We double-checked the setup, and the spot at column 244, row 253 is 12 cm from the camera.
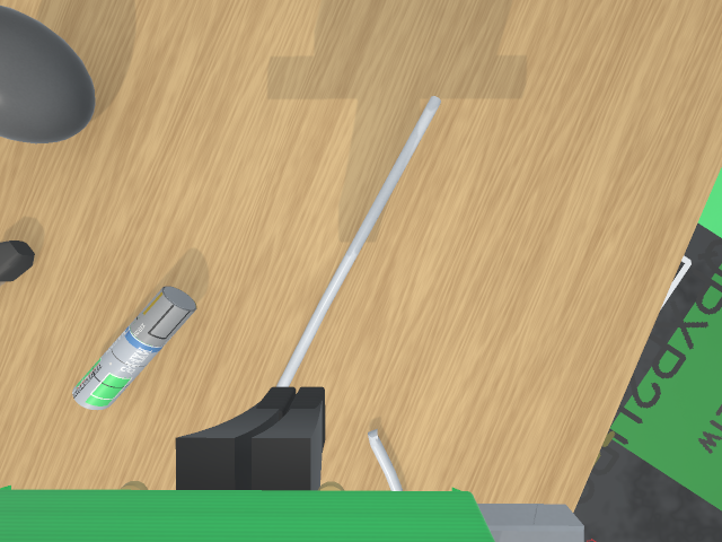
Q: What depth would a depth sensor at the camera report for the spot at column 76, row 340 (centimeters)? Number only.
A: 12
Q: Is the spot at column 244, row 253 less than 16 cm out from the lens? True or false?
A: true
